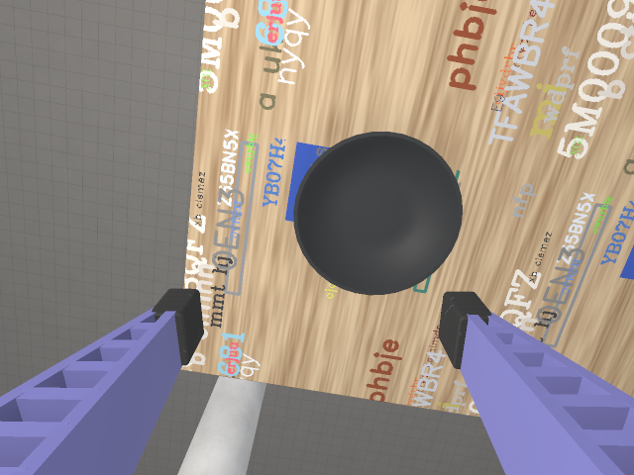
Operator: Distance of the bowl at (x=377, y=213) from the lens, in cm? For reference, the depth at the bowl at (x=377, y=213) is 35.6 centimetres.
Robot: 35.6
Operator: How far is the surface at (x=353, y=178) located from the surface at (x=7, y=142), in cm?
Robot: 121.5
